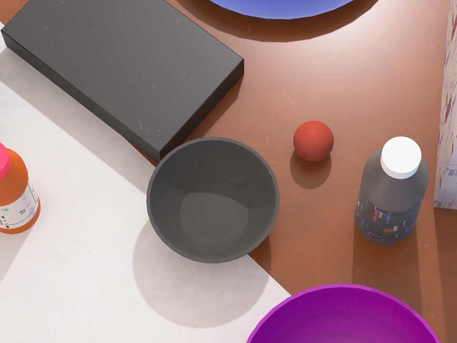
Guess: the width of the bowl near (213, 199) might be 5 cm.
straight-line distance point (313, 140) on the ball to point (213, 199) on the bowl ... 10.1 cm
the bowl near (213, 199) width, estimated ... 11 cm
